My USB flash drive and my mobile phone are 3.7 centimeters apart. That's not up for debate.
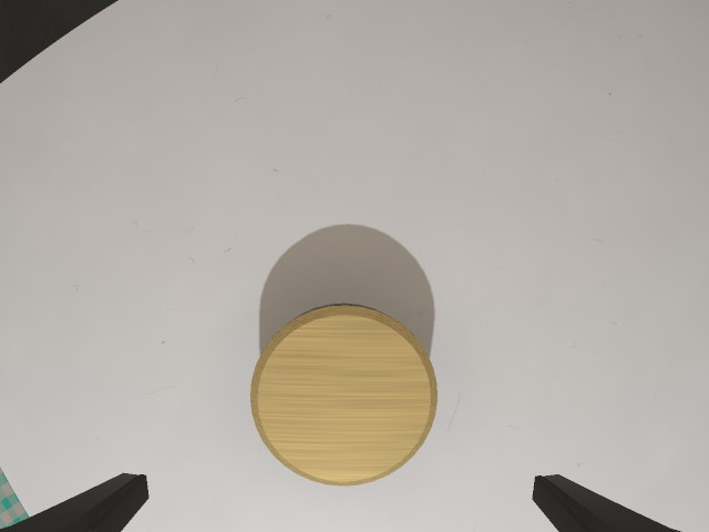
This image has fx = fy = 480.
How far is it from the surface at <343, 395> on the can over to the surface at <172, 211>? 13 centimeters
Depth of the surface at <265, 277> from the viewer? 24.3 centimeters
